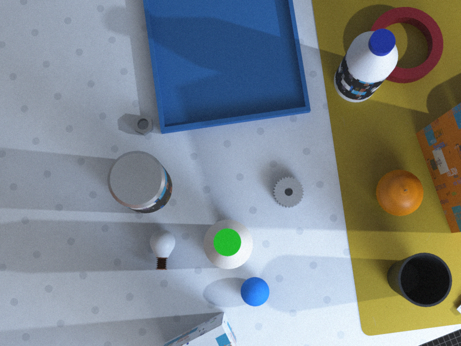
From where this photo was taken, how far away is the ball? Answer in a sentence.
The camera sees the ball at a depth of 91.8 centimeters.
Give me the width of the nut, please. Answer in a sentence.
The nut measures 2.8 centimeters across.
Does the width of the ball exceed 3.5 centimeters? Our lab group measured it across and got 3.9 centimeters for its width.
yes
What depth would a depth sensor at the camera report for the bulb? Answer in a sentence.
The distance between the lens and the bulb is 94.3 centimeters.
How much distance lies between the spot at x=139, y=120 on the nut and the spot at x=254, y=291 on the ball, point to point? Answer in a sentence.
The spot at x=139, y=120 on the nut and the spot at x=254, y=291 on the ball are 29.6 centimeters apart.
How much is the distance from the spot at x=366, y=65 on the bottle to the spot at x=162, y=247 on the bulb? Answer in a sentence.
A string stretched from the spot at x=366, y=65 on the bottle to the spot at x=162, y=247 on the bulb would measure 36.6 centimeters.
